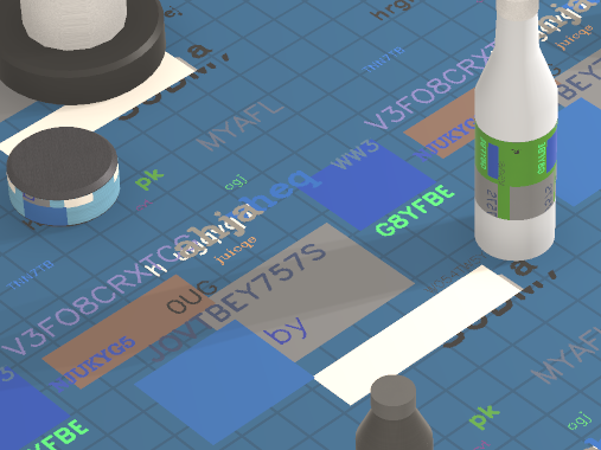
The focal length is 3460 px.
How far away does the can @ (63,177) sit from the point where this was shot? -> Approximately 2.61 m
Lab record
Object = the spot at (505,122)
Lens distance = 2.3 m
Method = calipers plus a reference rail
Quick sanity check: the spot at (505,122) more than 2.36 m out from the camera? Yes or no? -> No
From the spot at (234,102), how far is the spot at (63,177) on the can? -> Approximately 0.17 m
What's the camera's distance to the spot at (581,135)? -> Approximately 2.48 m
